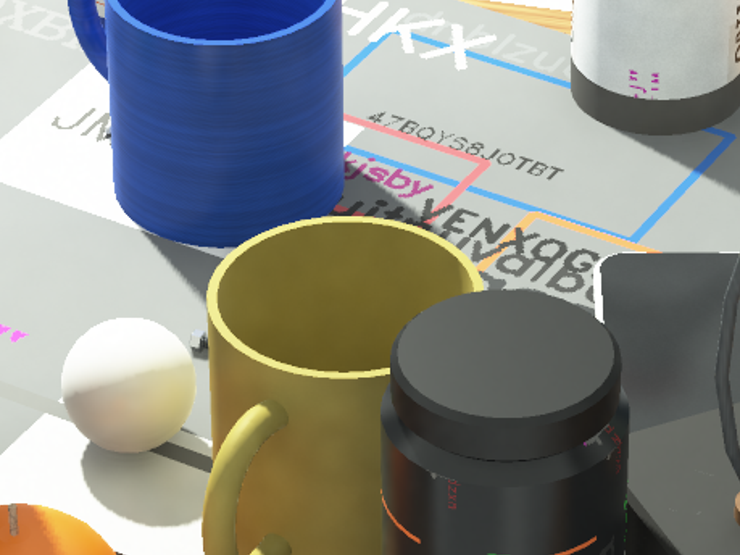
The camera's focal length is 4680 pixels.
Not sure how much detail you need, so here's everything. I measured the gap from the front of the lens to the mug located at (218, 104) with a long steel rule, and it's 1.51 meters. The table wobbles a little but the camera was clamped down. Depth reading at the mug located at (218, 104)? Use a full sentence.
The range from the camera to the mug located at (218, 104) is 1.51 meters.
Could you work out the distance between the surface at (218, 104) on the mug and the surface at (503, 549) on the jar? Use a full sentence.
From the surface at (218, 104) on the mug to the surface at (503, 549) on the jar it is 0.3 meters.
